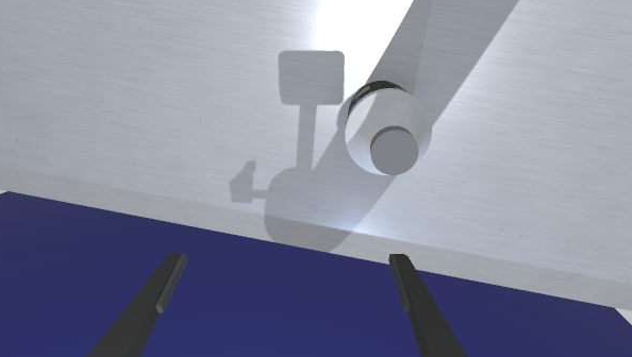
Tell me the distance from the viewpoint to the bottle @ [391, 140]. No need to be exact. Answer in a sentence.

In camera coordinates, the bottle @ [391, 140] has a depth of 20 centimeters.

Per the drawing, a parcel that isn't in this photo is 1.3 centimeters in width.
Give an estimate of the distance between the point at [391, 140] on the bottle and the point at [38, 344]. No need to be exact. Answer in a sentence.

The point at [391, 140] on the bottle and the point at [38, 344] are 74 centimeters apart.

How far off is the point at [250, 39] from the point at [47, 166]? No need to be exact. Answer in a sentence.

The distance from the point at [47, 166] to the point at [250, 39] is 34 centimeters.

